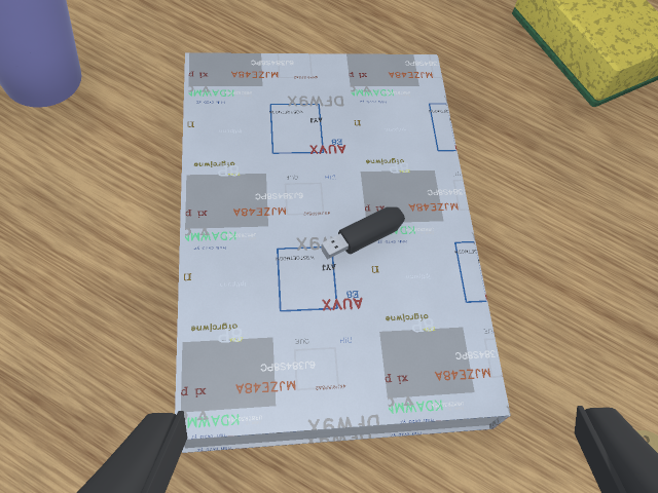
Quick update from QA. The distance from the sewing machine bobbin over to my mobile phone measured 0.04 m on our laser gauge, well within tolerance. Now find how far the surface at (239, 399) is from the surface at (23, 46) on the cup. 0.228 m.
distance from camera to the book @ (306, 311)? 0.337 m.
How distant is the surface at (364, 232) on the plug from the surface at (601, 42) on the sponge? 0.224 m.
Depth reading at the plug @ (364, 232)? 0.347 m.
